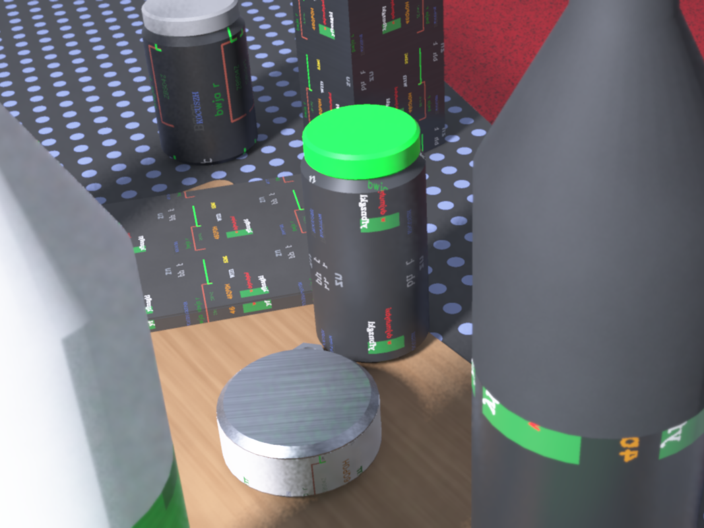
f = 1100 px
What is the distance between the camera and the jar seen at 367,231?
Its depth is about 585 millimeters.
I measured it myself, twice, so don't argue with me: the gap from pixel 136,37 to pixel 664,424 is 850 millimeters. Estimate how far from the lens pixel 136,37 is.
The camera is 1096 millimeters from pixel 136,37.
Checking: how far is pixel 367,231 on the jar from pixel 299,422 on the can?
I get 108 millimeters.
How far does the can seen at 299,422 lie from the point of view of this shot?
It's 553 millimeters away.
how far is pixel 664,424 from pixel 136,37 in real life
Straight line: 850 millimeters.
